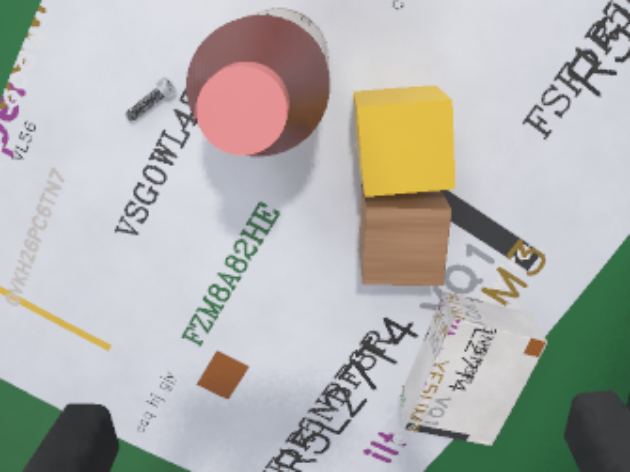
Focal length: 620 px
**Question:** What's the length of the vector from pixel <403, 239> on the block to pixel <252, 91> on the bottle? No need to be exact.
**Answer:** 17 cm

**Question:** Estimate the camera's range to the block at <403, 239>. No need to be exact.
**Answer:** 34 cm

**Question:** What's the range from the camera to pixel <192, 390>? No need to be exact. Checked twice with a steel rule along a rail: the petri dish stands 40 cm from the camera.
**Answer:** 44 cm

